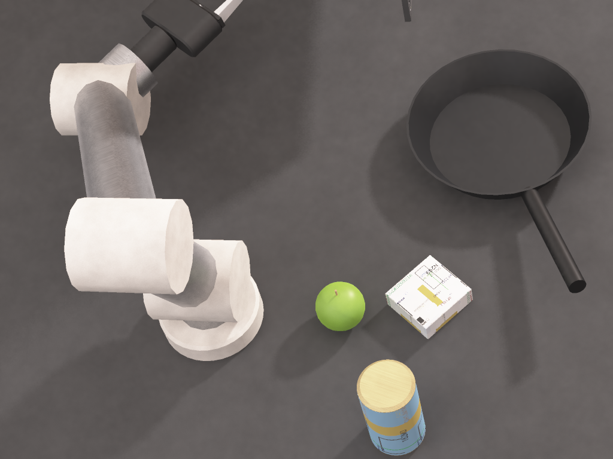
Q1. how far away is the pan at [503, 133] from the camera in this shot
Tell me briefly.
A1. About 1.87 m from the camera.

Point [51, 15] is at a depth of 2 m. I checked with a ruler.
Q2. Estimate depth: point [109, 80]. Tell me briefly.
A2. 1.74 m from the camera.

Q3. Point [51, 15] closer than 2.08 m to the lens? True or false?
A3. true

